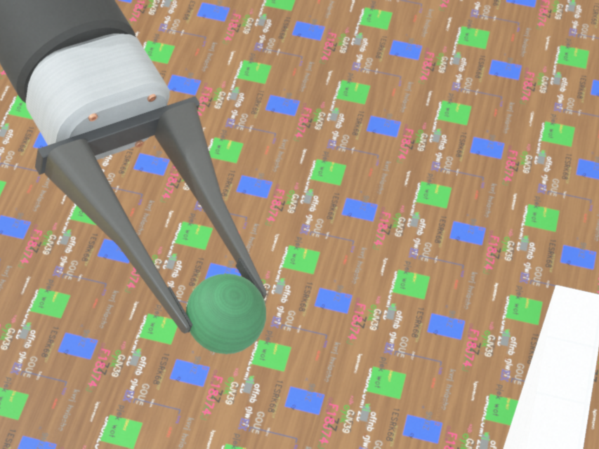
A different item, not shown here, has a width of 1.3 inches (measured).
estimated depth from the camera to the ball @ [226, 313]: 24.9 inches
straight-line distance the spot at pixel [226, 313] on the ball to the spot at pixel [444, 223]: 50.8 inches
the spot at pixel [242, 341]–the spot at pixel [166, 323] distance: 46.3 inches
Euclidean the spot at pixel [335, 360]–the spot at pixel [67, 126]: 44.9 inches
